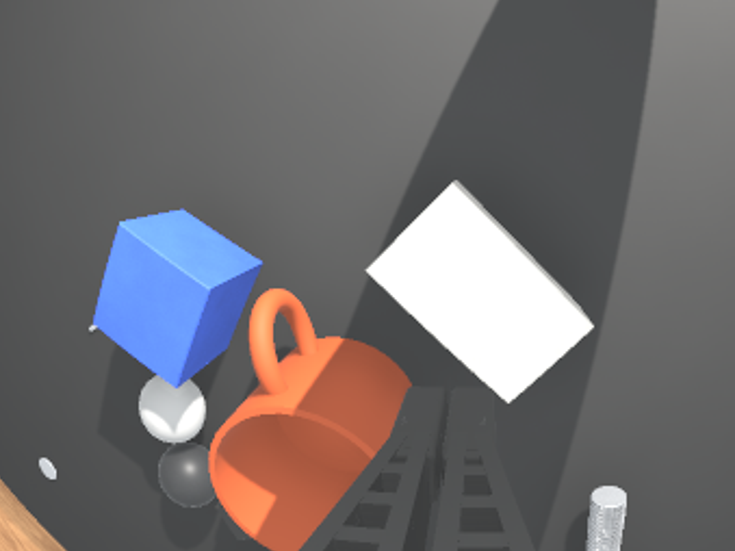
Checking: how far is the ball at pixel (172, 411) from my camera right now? Around 0.245 m
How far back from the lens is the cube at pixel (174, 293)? Around 0.203 m
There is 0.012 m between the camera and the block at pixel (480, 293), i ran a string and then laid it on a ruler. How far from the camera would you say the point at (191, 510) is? Around 0.309 m
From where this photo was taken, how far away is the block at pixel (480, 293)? I think there's been a mix-up: it looks like 0.195 m, not 0.012 m.
